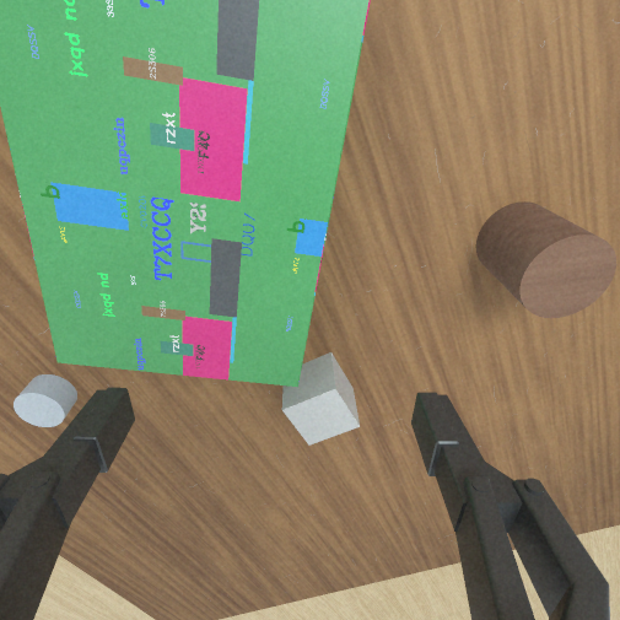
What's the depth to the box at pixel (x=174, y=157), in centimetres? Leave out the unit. 20.6
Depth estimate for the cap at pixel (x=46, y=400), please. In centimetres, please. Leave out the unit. 32.5
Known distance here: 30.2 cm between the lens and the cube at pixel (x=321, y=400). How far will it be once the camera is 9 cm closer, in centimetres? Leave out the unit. 21.2
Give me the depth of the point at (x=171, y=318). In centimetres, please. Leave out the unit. 25.6
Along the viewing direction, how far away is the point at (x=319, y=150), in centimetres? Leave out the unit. 20.6
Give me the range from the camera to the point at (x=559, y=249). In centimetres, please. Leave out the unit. 22.1
